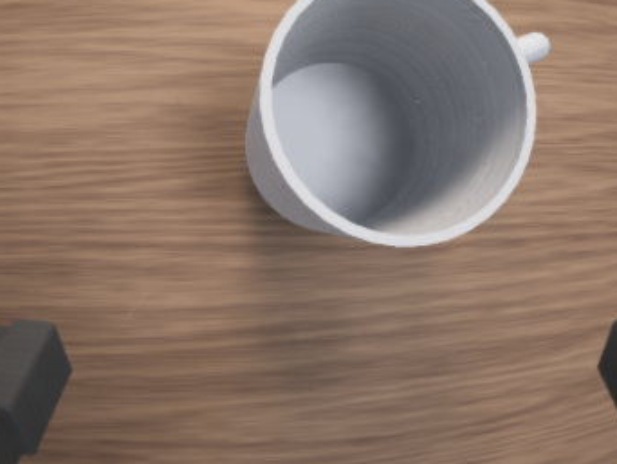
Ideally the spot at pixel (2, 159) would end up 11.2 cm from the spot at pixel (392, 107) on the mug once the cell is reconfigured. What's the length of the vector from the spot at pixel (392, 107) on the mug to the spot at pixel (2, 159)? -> 18.8 cm
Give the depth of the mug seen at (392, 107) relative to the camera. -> That's 26.6 cm.
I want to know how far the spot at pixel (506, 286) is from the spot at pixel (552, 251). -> ~3.3 cm
